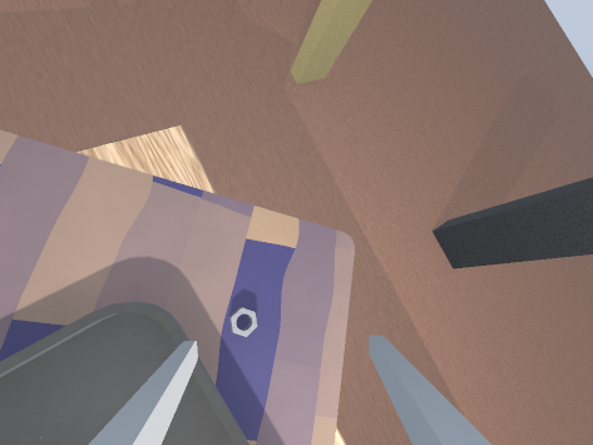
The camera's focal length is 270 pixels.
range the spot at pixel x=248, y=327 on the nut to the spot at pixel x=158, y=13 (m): 1.64
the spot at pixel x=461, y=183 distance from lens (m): 1.753
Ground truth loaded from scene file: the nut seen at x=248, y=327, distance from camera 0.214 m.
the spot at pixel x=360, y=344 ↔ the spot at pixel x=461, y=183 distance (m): 1.277
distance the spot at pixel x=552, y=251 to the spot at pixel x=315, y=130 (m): 1.201
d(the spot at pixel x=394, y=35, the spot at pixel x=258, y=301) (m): 2.335
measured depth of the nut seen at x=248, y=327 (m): 0.214
